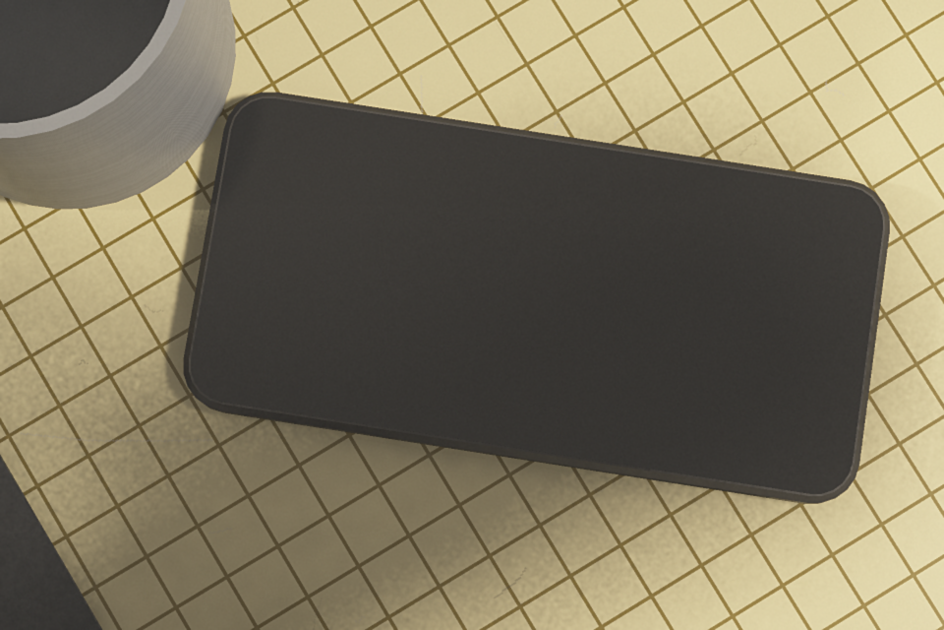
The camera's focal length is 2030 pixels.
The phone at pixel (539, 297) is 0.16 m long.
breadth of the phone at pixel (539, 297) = 0.078 m
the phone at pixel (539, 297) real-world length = 0.16 m
